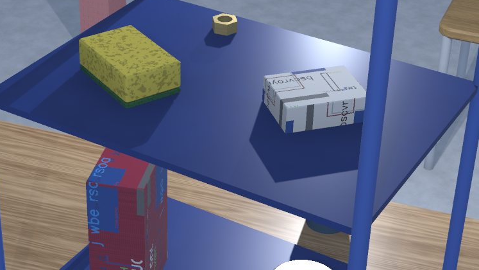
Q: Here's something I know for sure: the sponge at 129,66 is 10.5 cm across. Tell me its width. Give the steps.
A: True size ~ 10.5 cm (given)
Answer: 10.5 cm
